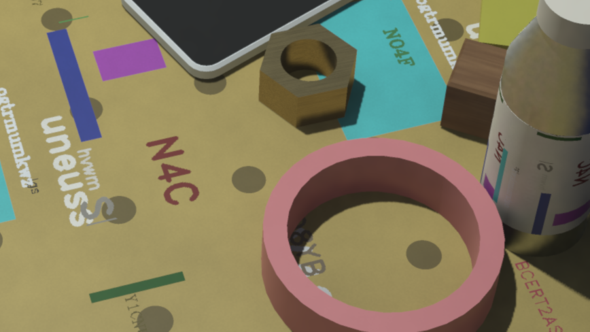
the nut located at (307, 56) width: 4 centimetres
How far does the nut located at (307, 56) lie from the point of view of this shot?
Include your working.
Physical size = 4.0 cm (as stated)
Edges: (262, 63), (351, 87)
Size in the image = √((351 − 262)² + (87 − 63)²) = 92 px
Focal length ≈ 1690 px
Depth = focal length × physical size ÷ size in the image = 1690 × 4.0 ÷ 92 = 73.5 cm
